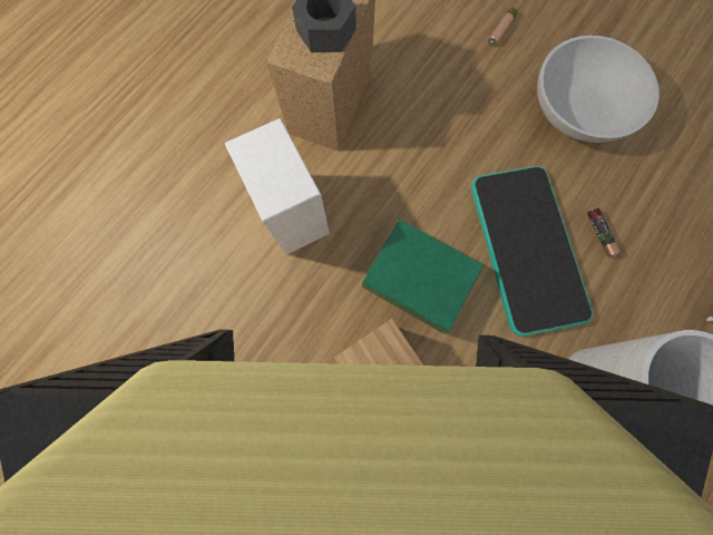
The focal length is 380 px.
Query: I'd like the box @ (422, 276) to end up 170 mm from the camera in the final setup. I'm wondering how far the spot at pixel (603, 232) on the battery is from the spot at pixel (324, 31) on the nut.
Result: 285 mm
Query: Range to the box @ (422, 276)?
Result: 310 mm
